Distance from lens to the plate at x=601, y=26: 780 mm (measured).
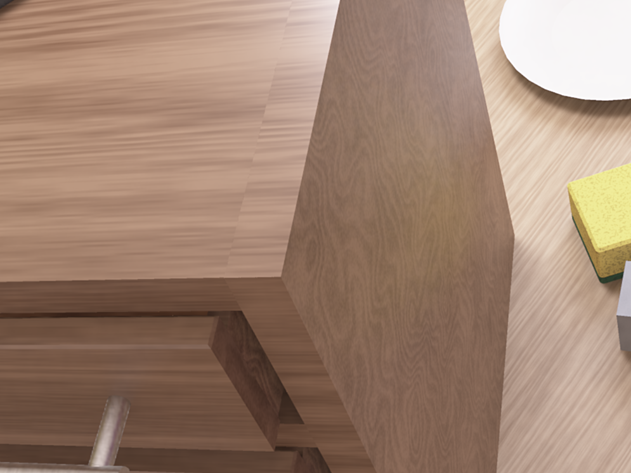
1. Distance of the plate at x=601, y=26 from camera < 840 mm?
yes
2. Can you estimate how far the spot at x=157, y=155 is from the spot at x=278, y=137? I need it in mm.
36 mm
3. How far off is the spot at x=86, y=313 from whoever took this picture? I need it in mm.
410 mm
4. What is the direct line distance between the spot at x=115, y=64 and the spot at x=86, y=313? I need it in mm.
93 mm
